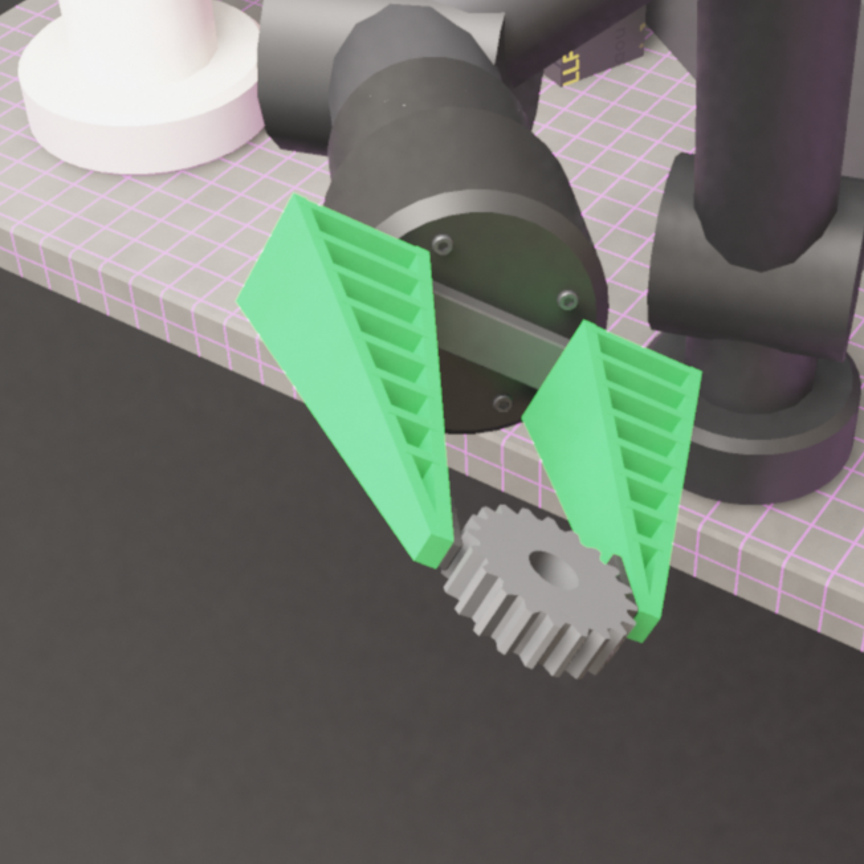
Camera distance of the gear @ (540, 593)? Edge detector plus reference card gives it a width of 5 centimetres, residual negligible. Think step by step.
Physical size = 5.0 cm (from the question)
Edges: (462, 542), (619, 646)
Size in pixels = √((619 - 462)² + (646 - 542)²) = 188 px
Focal length ≈ 1810 px
Distance = focal length · physical size / size in pixels = 1810 · 5.0 / 188 = 48.1 cm
